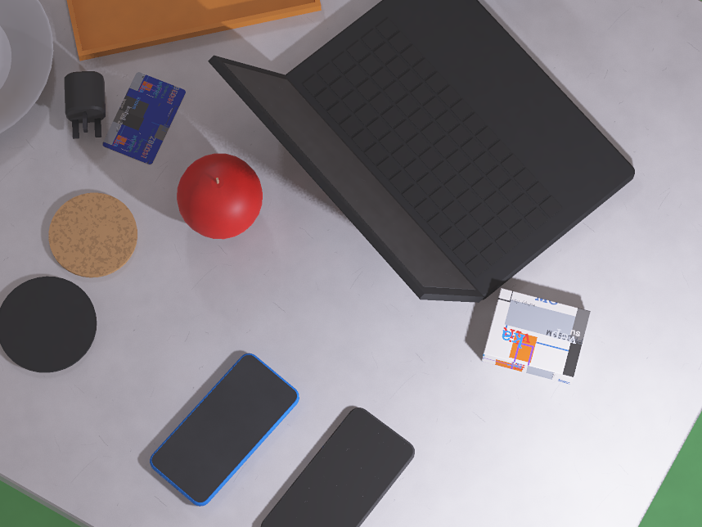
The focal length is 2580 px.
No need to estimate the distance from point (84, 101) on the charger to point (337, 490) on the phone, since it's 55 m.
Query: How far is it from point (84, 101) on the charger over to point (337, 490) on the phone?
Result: I think there's been a mix-up: it looks like 0.46 m, not 55 m.
